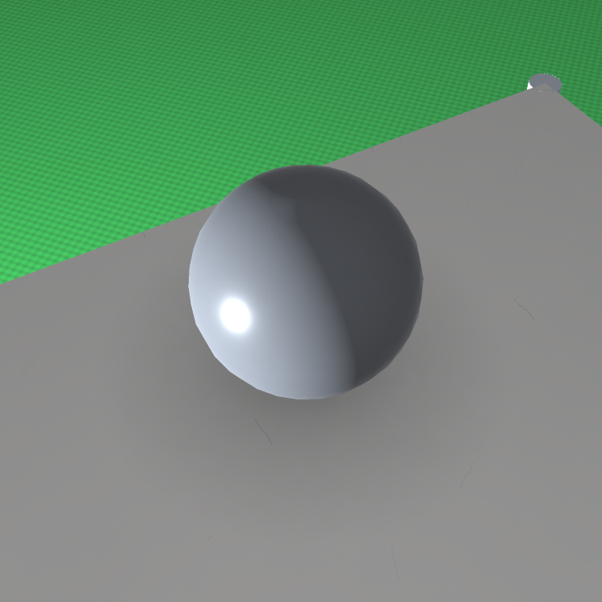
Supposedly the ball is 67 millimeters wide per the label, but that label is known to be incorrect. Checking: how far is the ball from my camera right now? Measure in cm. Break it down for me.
True size: about 6.3 cm
Edges: (209, 217), (402, 346)
Apparent size = sqrt((402 - 209)^2 + (346 - 217)^2) = 232 px
Focal length: about 840 px
Depth = focal length * true size / apparent size = 840 * 6.3 / 232 = 22.8 cm
